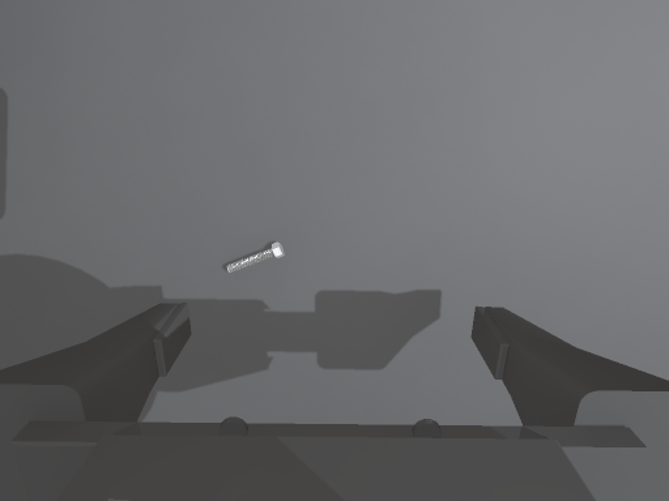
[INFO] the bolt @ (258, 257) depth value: 143 mm
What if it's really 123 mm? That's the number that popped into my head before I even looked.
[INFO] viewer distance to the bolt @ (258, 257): 143 mm
